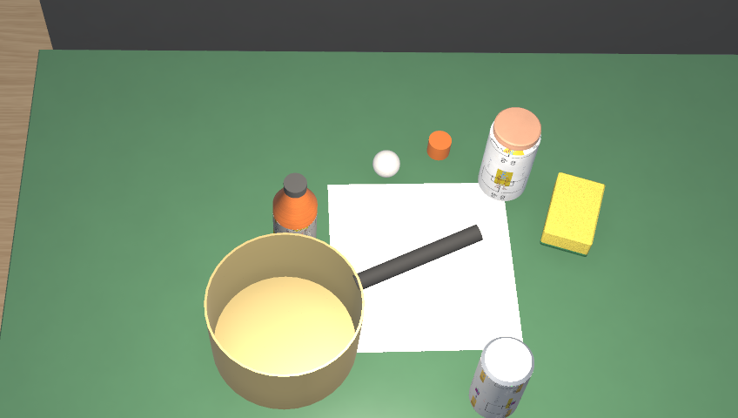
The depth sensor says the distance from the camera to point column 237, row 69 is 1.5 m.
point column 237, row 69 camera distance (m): 1.5
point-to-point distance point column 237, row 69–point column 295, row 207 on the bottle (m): 0.3
